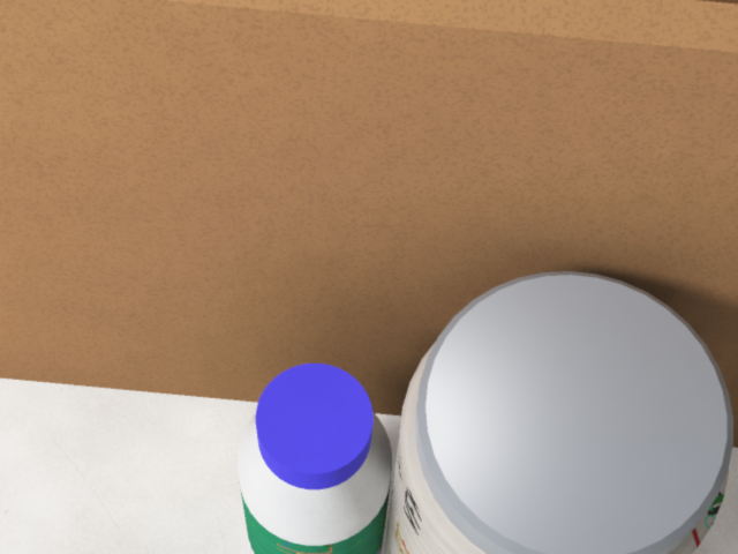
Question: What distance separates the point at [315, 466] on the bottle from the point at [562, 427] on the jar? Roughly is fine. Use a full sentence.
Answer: A string stretched from the point at [315, 466] on the bottle to the point at [562, 427] on the jar would measure 6cm.

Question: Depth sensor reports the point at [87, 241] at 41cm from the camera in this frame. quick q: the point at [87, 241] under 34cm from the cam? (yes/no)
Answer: no

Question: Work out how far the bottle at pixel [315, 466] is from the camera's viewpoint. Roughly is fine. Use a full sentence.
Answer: The distance from the camera to the bottle at pixel [315, 466] is 39cm.

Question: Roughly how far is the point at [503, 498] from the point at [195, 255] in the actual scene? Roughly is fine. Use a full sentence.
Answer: A string stretched from the point at [503, 498] to the point at [195, 255] would measure 11cm.

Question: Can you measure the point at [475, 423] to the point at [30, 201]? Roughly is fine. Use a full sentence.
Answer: A string stretched from the point at [475, 423] to the point at [30, 201] would measure 13cm.

